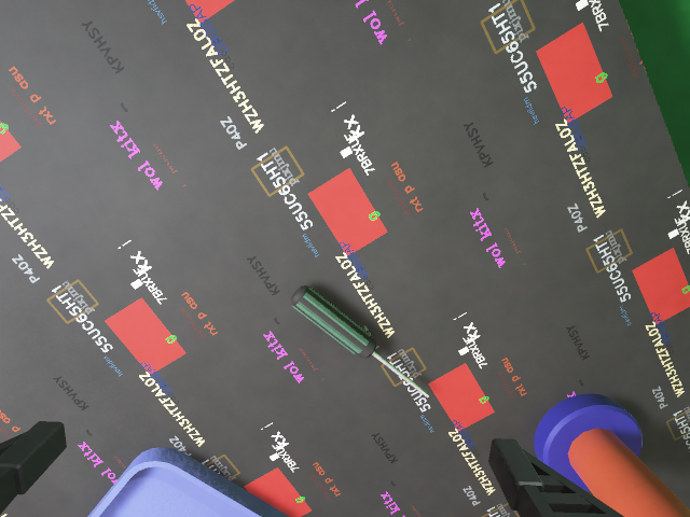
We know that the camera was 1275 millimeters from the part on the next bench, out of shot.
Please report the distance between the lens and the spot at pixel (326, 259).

It's roughly 338 millimeters from the lens.

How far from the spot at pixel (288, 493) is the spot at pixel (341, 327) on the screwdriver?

roughly 182 millimeters

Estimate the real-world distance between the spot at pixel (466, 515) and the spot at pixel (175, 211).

386 millimeters or so.

